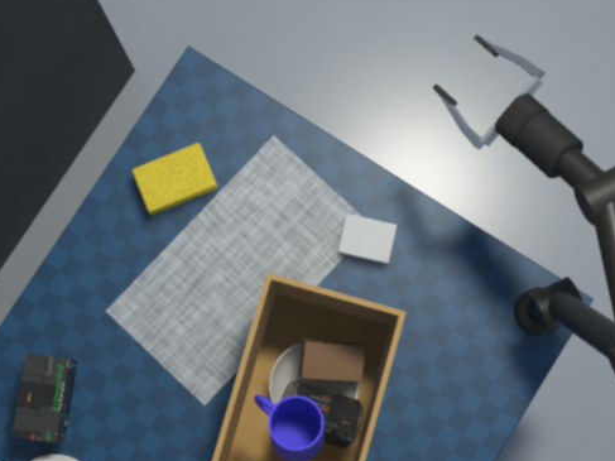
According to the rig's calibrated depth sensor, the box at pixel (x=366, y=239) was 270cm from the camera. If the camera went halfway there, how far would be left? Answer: That comes to 135cm.
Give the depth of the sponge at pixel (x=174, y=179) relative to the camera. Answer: That's 270cm.
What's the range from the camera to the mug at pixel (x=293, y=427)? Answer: The camera is 249cm from the mug at pixel (x=293, y=427).
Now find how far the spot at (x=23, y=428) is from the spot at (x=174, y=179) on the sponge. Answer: It comes to 58cm.
